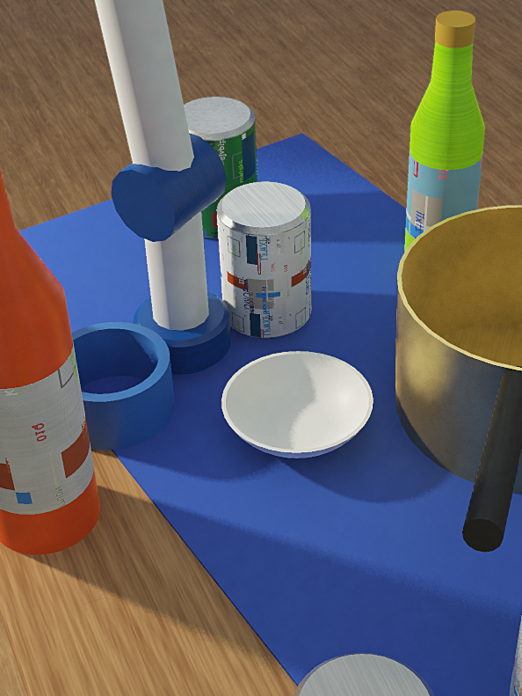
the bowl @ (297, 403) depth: 932 millimeters
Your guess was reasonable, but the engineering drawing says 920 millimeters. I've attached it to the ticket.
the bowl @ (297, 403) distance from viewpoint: 920 millimeters
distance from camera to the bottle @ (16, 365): 718 millimeters
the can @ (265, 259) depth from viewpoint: 932 millimeters
